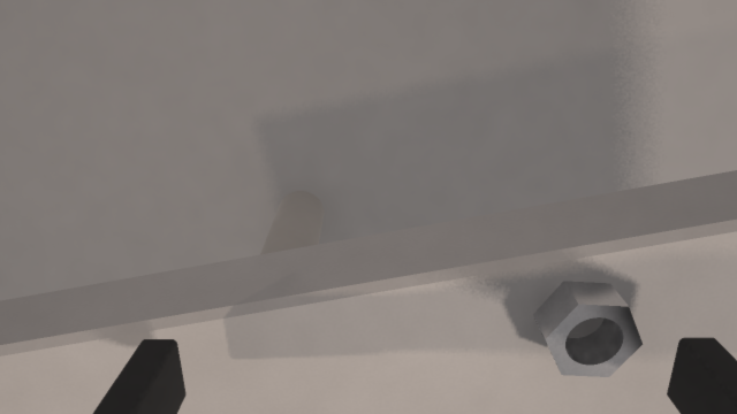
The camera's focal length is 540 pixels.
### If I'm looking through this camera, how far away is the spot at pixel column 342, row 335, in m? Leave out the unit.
0.134

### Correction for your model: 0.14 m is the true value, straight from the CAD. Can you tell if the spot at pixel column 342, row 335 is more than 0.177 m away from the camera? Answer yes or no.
no

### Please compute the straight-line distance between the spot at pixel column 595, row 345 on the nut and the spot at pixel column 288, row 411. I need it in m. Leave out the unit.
0.083

